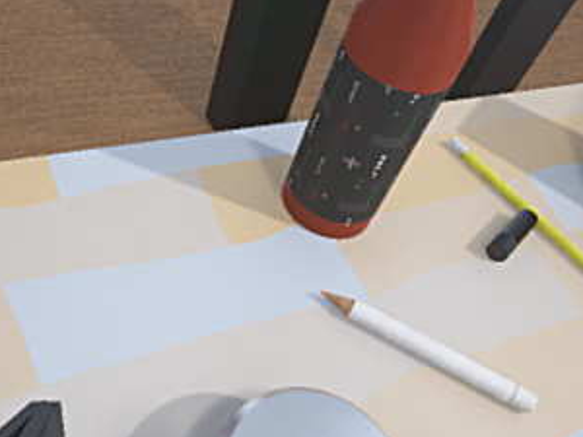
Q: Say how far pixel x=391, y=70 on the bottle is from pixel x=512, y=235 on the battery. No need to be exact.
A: Around 17 centimeters.
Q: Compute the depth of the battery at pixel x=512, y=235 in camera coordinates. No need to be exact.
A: Around 42 centimeters.
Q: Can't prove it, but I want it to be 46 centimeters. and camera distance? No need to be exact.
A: Around 42 centimeters.
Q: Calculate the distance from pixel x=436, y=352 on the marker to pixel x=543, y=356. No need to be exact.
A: Around 8 centimeters.
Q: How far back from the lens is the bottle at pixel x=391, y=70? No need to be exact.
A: Around 31 centimeters.
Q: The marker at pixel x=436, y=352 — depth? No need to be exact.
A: Around 35 centimeters.
